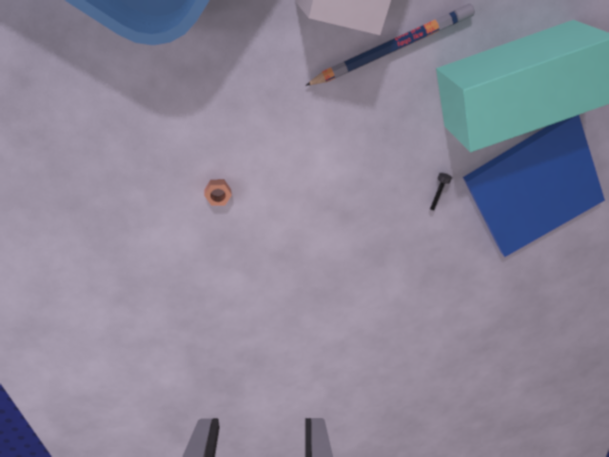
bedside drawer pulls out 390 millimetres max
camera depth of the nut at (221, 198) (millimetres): 427
